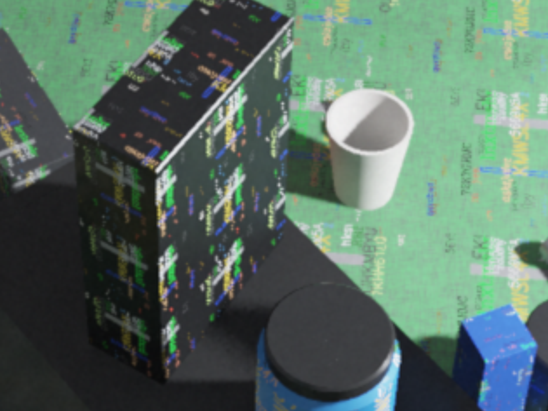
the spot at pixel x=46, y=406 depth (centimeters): 139.4
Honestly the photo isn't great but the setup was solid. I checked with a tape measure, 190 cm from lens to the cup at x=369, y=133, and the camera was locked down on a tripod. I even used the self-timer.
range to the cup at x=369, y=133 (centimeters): 190
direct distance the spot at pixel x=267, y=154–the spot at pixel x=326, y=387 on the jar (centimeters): 18.5
